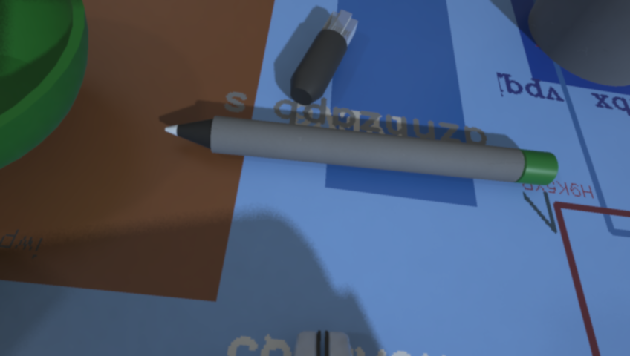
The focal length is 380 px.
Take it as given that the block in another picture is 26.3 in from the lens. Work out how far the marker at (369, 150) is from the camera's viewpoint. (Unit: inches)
~5.1 in.
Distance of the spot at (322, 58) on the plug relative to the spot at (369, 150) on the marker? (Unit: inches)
~1.7 in.
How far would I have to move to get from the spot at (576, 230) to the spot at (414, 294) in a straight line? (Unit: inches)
~2.7 in.
